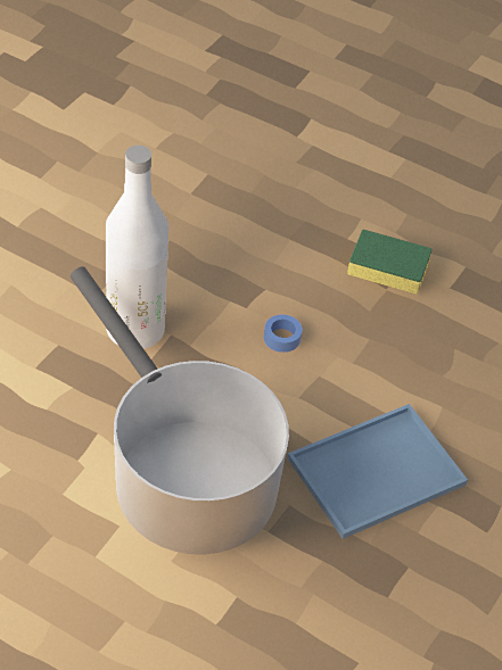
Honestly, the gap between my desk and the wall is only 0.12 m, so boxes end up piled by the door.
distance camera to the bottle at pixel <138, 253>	1.74 m
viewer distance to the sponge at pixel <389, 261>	1.97 m
